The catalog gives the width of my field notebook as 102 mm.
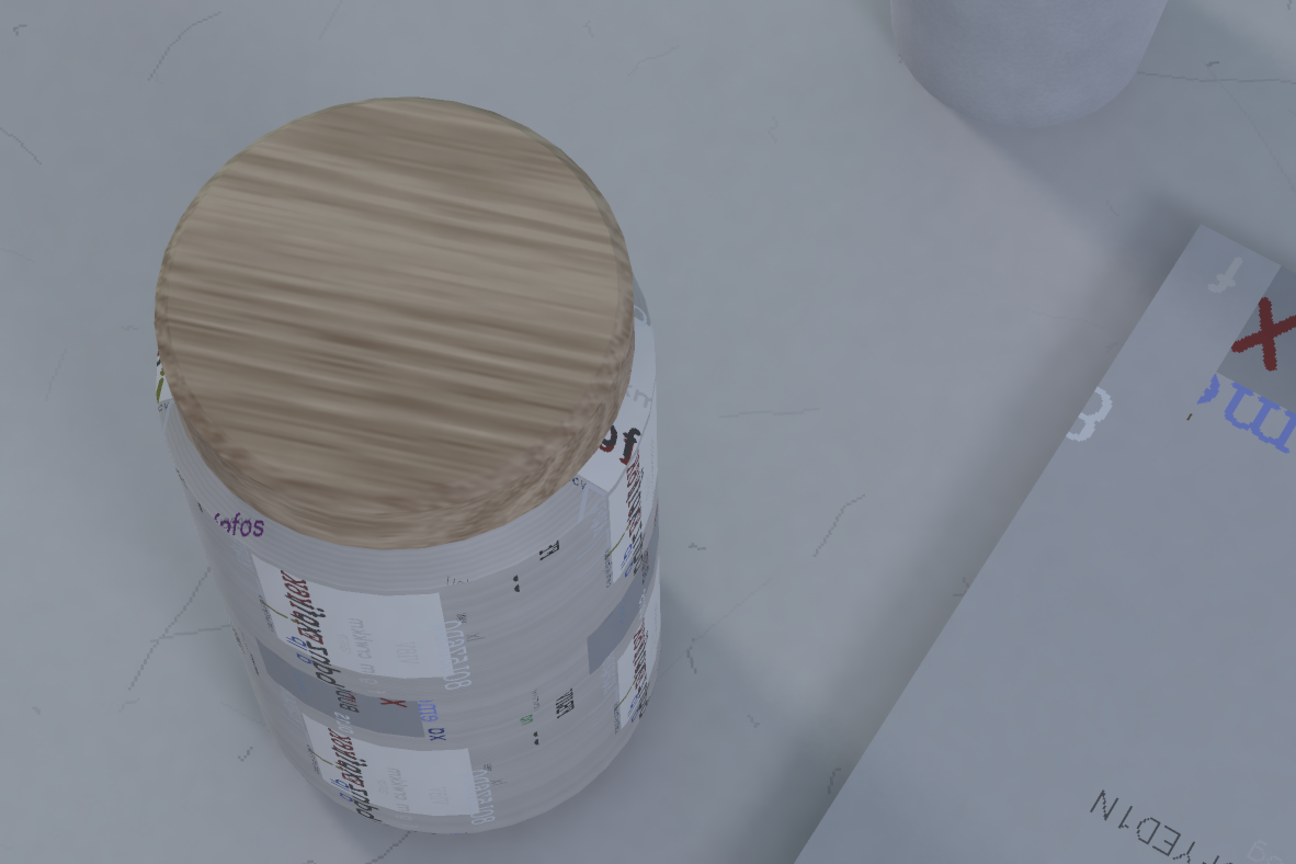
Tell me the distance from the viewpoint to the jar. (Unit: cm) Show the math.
Actual span ≈ 6.5 cm
Edge pixels: (176, 470), (657, 461)
Span in the image = √((657 - 176)² + (470 - 461)²) = 481 px
Focal length ≈ 2920 px
Distance from the camera = focal length · actual span / span in the image = 2920 · 6.5 / 481 = 39.5 cm
